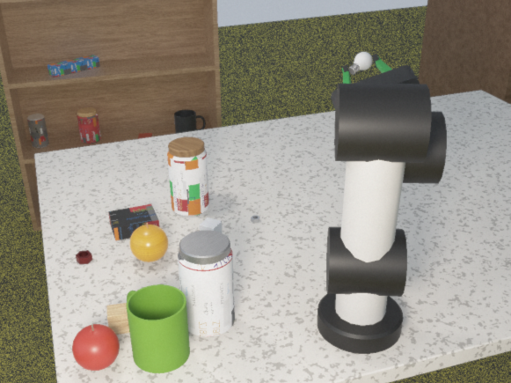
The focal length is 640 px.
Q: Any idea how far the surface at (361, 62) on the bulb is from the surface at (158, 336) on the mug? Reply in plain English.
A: Measured point to point, the surface at (361, 62) on the bulb and the surface at (158, 336) on the mug are 56.2 cm apart.
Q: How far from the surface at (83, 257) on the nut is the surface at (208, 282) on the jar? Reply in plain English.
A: In the real scene, the surface at (208, 282) on the jar and the surface at (83, 257) on the nut are separated by 33.1 cm, point to point.
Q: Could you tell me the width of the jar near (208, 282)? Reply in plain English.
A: The jar near (208, 282) has a width of 7.8 cm.
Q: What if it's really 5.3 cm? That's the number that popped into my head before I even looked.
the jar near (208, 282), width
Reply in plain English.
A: The width of the jar near (208, 282) is 7.8 cm.
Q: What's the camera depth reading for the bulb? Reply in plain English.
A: The bulb sits 107.4 cm from the camera.
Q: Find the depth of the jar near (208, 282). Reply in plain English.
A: The jar near (208, 282) has a depth from the camera of 92 cm.
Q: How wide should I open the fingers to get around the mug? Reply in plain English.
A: Measured across, the mug comes to 8.1 cm.
